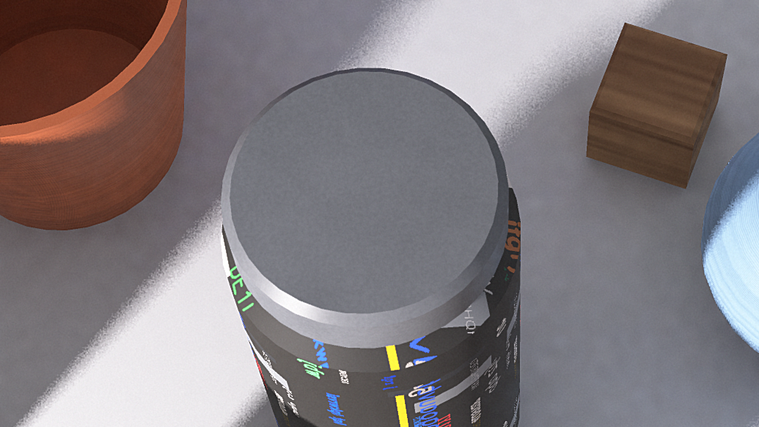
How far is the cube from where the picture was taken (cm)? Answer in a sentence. The distance between the lens and the cube is 50.6 centimeters.
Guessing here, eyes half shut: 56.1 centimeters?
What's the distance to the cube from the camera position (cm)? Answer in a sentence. The distance from the camera to the cube is 50.6 centimeters.
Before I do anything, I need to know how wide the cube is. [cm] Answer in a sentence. The span of the cube from edge to edge is 3.1 centimeters.
